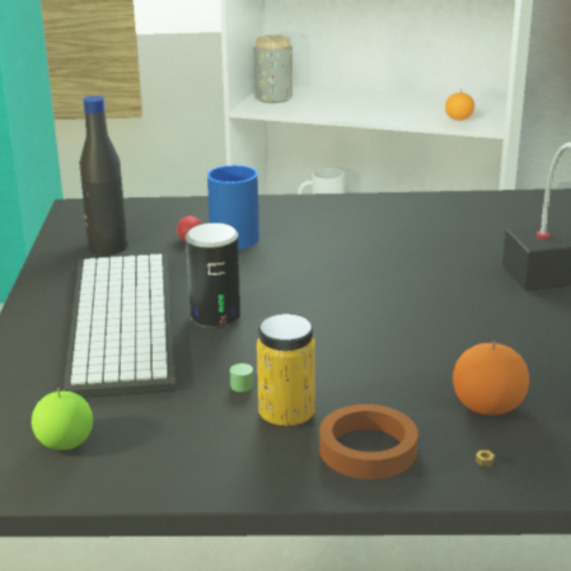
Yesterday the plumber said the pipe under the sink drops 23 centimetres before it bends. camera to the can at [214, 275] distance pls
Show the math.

Physical size ≈ 13.2 cm
Edges: (210, 224), (216, 326)
Size in the image = sqrt((216 - 210)^2 + (326 - 224)^2) = 102 px
Focal length ≈ 1050 px
Depth = focal length * physical size / size in the image = 1050 * 13.2 / 102 = 135.9 cm
